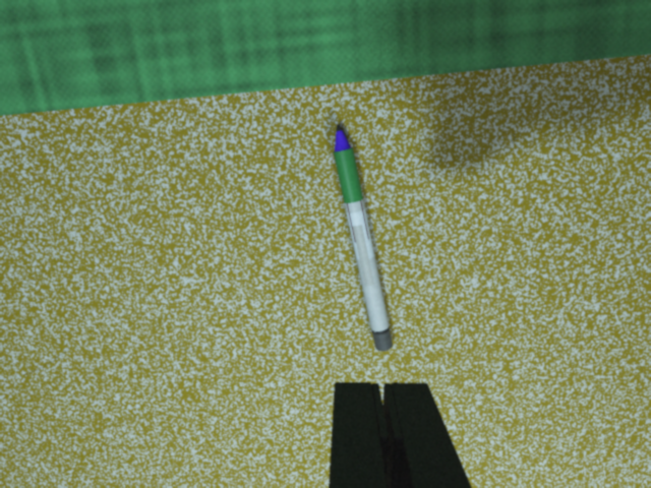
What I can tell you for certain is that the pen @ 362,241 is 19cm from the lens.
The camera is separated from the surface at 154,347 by 22cm.
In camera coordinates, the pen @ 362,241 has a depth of 19cm.
